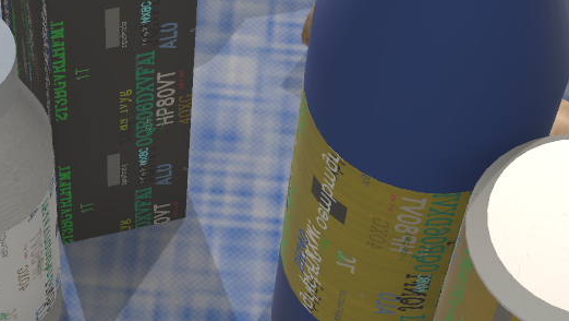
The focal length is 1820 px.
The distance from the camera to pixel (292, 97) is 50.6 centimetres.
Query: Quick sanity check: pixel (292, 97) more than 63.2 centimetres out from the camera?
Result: No.
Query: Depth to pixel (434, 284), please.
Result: About 40.1 centimetres.
